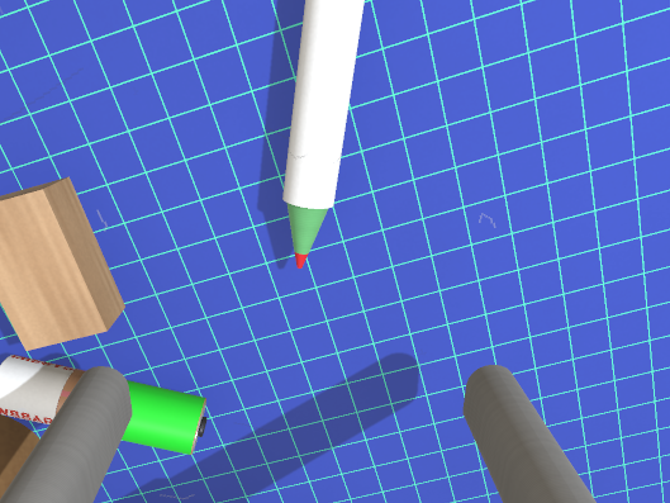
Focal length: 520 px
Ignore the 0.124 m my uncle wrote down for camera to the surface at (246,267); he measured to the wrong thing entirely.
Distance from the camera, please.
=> It's roughly 0.125 m from the lens.
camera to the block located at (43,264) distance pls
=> Somewhere near 0.109 m.
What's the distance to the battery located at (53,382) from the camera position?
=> The depth is 0.122 m.
